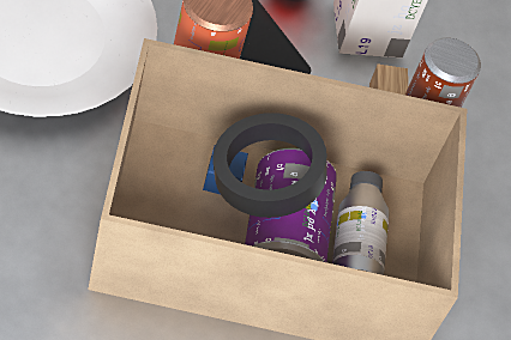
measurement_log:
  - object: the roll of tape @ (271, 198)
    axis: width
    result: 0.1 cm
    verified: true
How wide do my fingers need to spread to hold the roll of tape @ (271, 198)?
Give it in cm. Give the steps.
0.1 cm can't be right, so I'll go by the picture.
Distance ~ 120.0 cm
Edges: (214, 172), (327, 158)
Size in the image = sqrt((327 - 214)**2 + (172 - 158)**2) = 114 px
Focal length ~ 1360 px
Real size = distance * size in the image / focal length = 120.0 * 114 / 1360 = 10.1 cm
